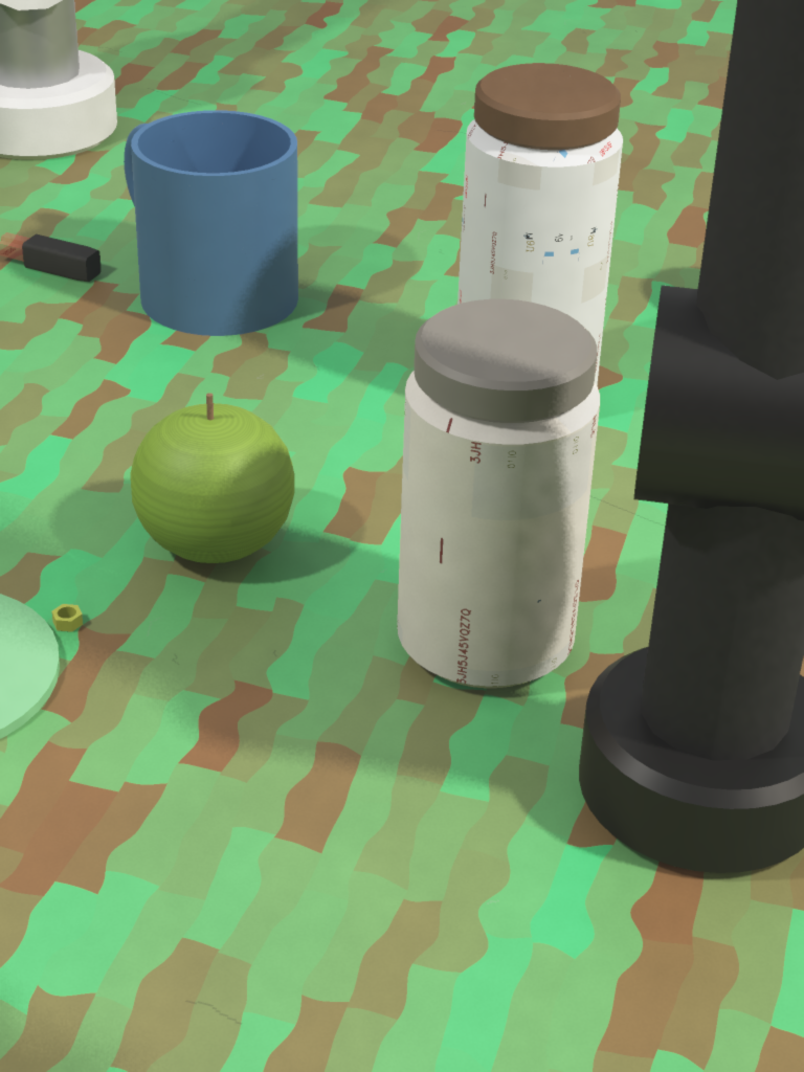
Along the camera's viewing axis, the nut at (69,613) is 65 centimeters out.
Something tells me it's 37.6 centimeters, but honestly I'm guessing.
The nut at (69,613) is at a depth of 65 centimeters.
